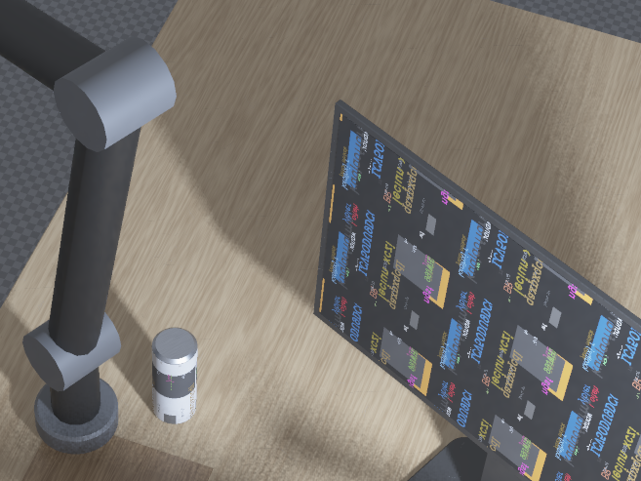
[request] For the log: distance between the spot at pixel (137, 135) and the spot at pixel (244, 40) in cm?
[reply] I get 96 centimeters.
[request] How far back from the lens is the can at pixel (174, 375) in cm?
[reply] It's about 218 centimeters away.
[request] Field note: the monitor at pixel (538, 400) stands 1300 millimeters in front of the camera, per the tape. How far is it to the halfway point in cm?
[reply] It works out to 65 centimeters.
